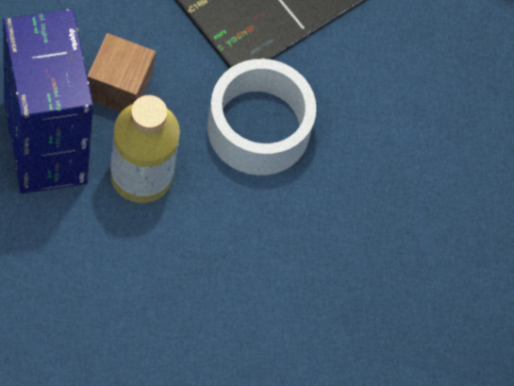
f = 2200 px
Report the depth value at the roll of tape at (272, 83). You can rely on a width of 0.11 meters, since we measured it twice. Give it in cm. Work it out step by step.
Real span = 11.0 cm (your figure)
Opposite edges: (211, 107), (311, 127)
Span in pixels = √((311 − 211)² + (127 − 107)²) = 102 px
Distance from the camera = focal length × real span / span in pixels = 2200 × 11.0 / 102 = 237.3 cm
